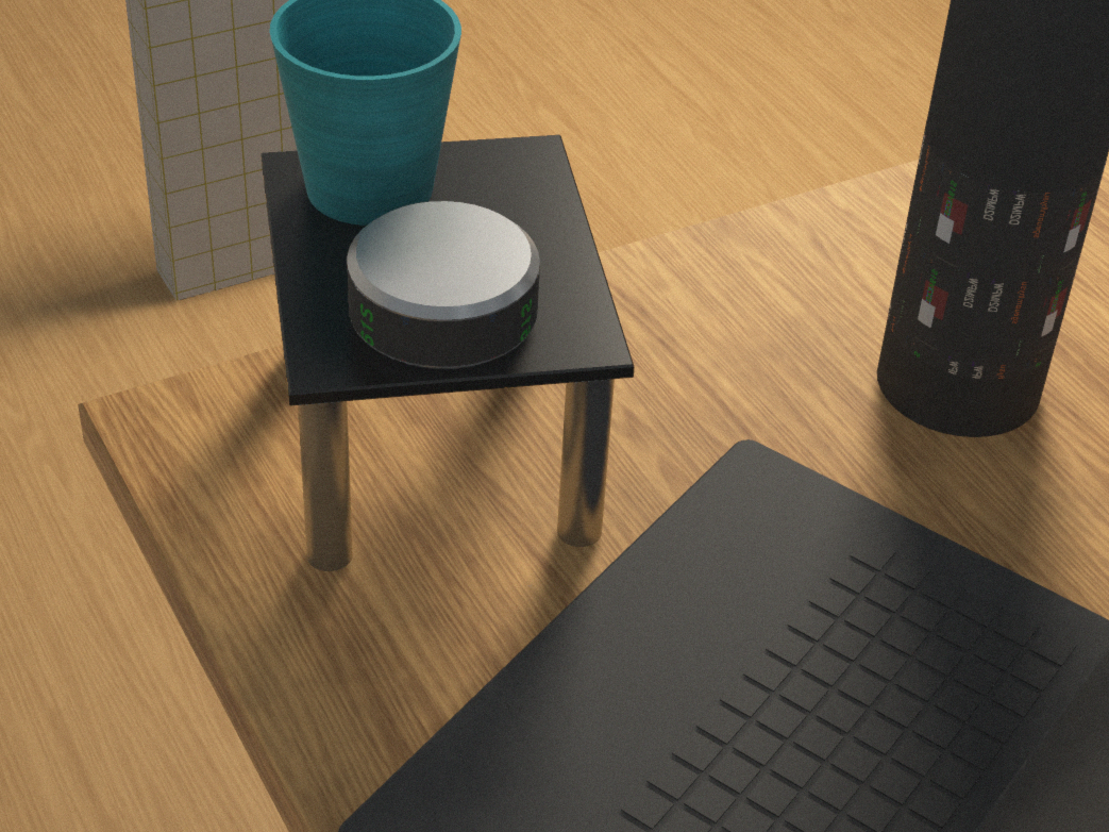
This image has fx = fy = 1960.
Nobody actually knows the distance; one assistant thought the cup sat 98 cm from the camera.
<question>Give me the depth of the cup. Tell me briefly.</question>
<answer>88.2 cm or so.</answer>
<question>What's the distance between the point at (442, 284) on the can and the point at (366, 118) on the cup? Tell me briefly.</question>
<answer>That's roughly 9.3 cm.</answer>
